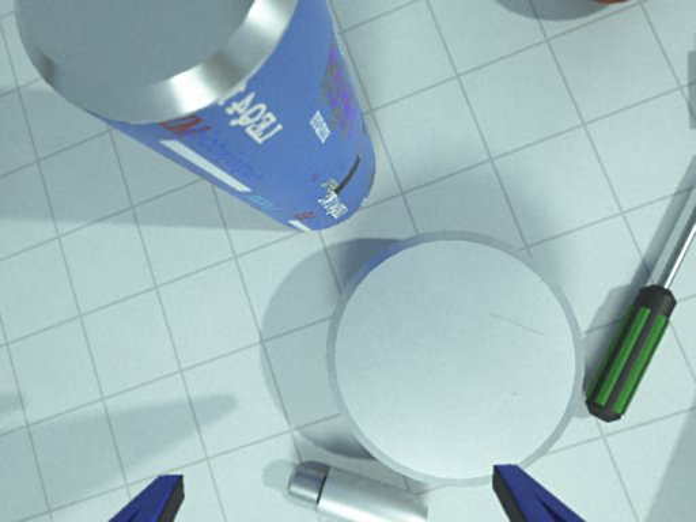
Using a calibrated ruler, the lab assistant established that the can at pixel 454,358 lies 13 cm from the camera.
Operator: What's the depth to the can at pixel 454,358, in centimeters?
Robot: 13 cm
